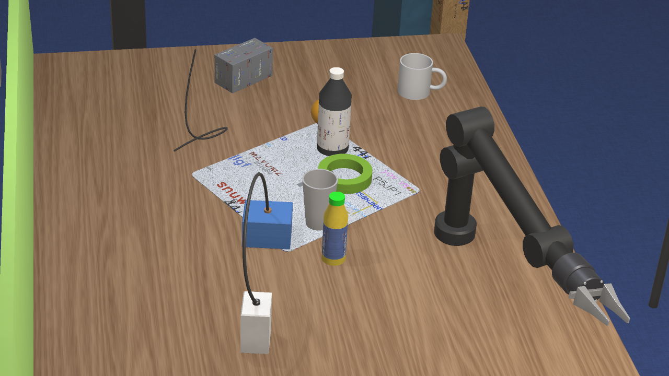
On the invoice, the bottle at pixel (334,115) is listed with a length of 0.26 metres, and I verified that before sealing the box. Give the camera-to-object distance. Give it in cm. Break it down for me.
True size ~ 26.0 cm (from the question)
Endpoints: (332, 155), (336, 67)
Apparent size = sqrt((336 - 332)**2 + (155 - 67)**2) = 88 px
Focal length ~ 1350 px
Distance from the camera = focal length * true size / apparent size = 1350 * 26.0 / 88 = 398.9 cm
